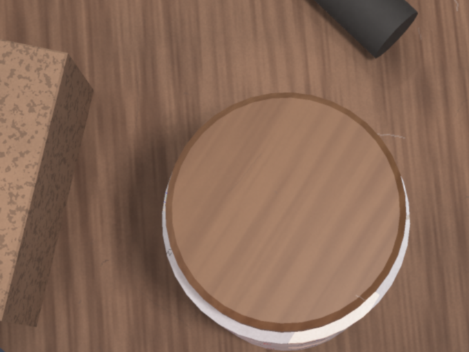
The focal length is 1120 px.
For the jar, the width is 7 centimetres.
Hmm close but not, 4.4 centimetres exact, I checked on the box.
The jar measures 4.4 centimetres across.
